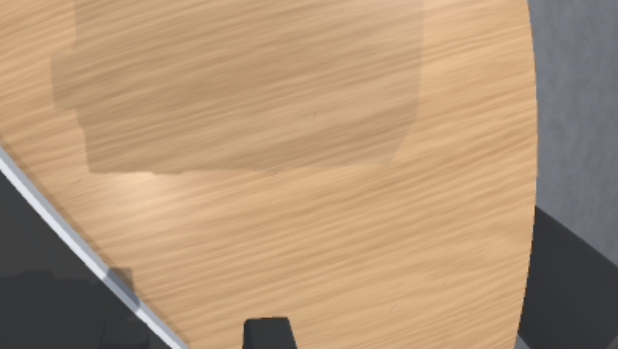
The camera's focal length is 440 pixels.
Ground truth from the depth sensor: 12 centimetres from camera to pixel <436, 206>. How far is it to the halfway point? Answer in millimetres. 60 mm
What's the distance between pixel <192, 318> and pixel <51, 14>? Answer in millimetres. 85 mm
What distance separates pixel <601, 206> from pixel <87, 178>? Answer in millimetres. 1473 mm
